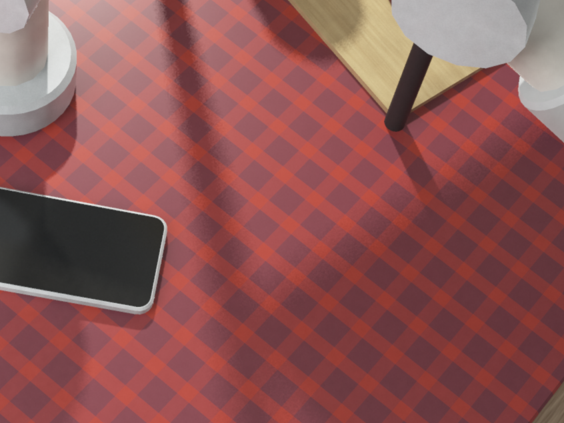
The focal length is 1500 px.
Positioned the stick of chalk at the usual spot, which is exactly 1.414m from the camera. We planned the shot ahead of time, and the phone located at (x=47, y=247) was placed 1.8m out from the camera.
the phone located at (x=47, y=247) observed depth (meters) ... 1.8
